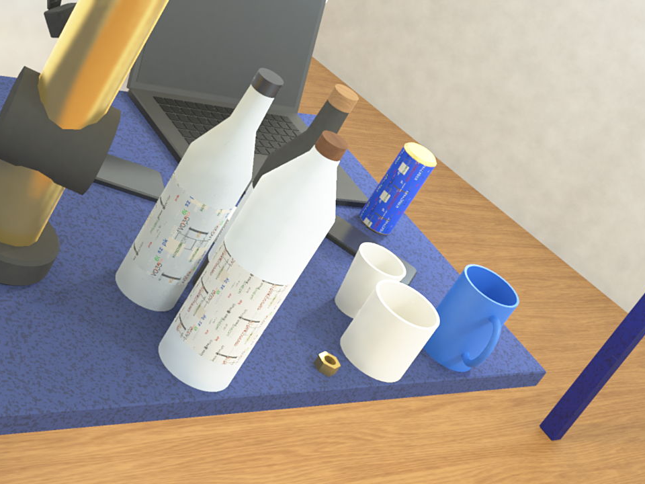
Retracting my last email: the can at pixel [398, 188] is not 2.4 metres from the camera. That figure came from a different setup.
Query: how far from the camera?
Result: 2.04 metres
